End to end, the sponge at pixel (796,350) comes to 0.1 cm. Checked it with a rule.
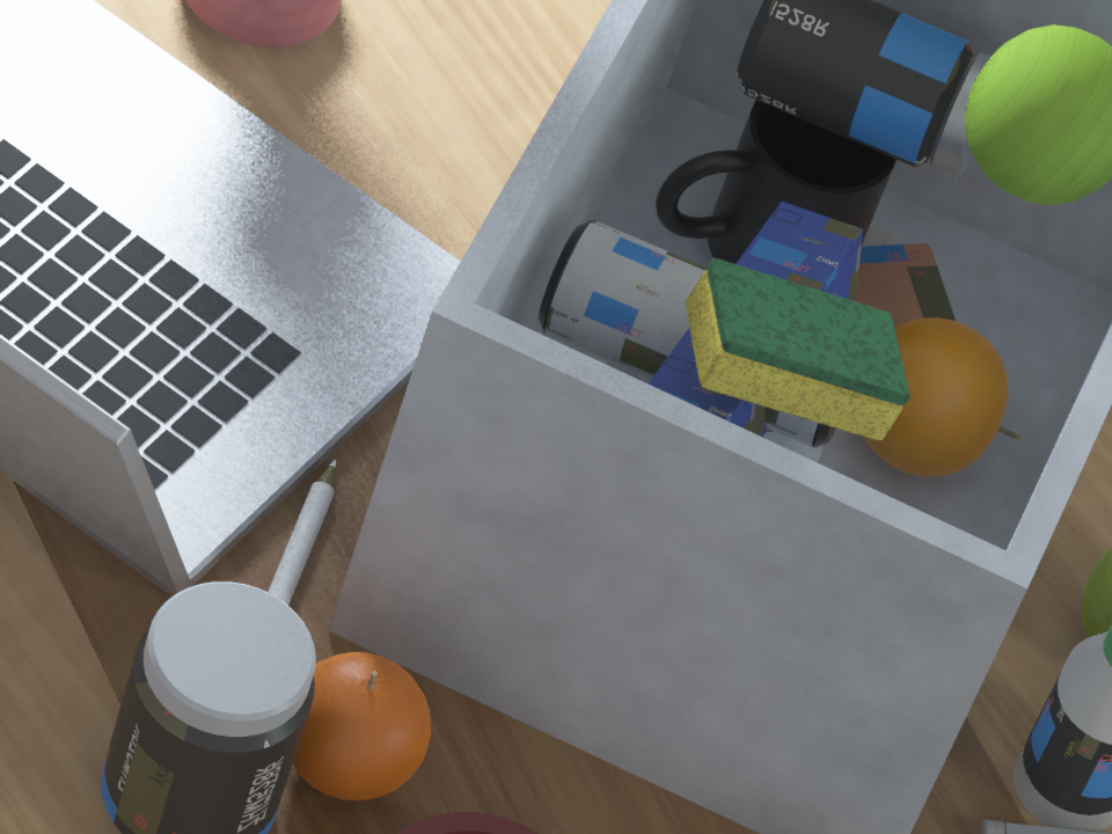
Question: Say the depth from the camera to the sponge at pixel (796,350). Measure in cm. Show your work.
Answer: 0.1 cm can't be right, so I'll go by the picture.
Physical size ≈ 9.5 cm
Edge pixels: (687, 316), (907, 384)
Apparent size = √((907 − 687)² + (384 − 316)²) = 230 px
Focal length ≈ 5800 px
Distance = focal length × physical size ÷ apparent size = 5800 × 9.5 ÷ 230 = 239.6 cm
